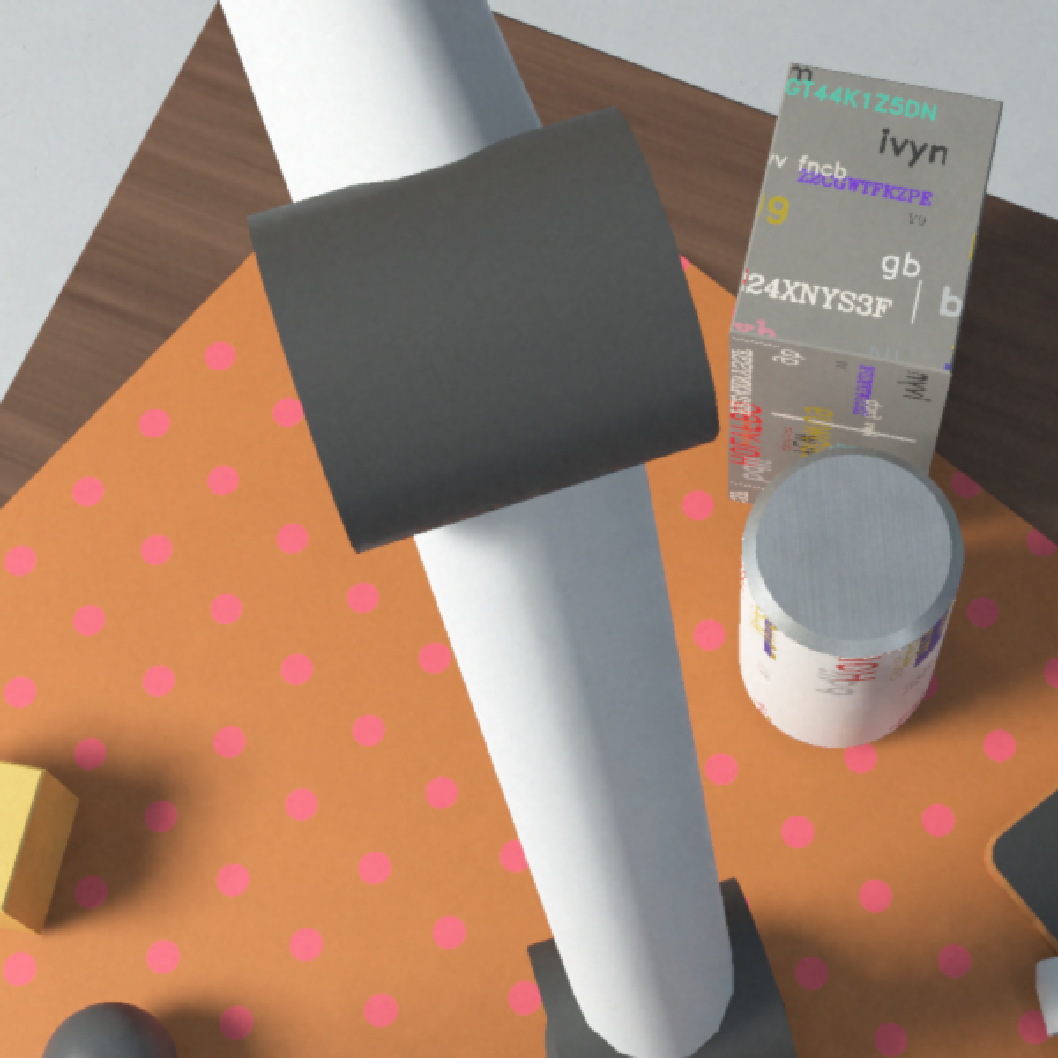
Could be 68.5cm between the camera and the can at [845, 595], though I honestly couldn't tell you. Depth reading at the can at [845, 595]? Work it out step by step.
Real size ≈ 6.3 cm
Opposite edges: (740, 595), (952, 600)
Size in the image = √((952 − 740)² + (600 − 595)²) = 212 px
Focal length ≈ 2510 px
Distance = focal length × real size / size in the image = 2510 × 6.3 / 212 = 74.6 cm
